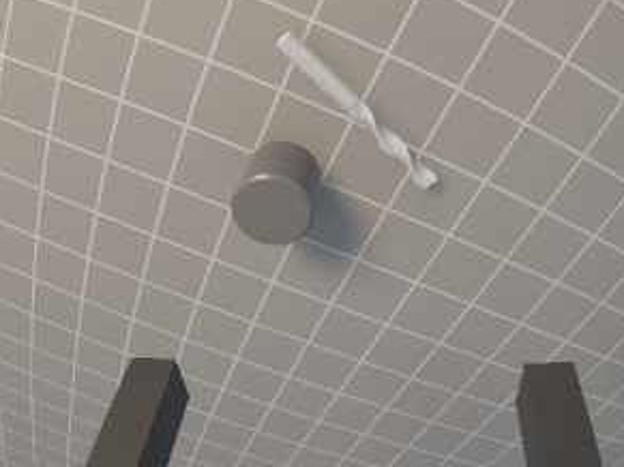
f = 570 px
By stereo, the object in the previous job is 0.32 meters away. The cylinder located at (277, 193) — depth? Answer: It's about 0.196 meters away.
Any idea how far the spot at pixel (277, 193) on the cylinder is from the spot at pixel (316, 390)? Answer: Around 0.141 meters.
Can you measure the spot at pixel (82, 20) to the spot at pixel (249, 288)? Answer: Somewhere around 0.137 meters.
